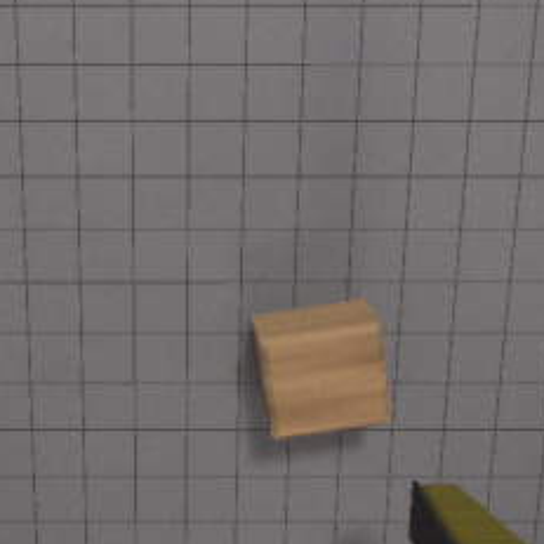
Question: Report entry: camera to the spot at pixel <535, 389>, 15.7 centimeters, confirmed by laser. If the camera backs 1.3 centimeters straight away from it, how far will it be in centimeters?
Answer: 17

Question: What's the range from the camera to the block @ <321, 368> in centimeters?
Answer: 13.6

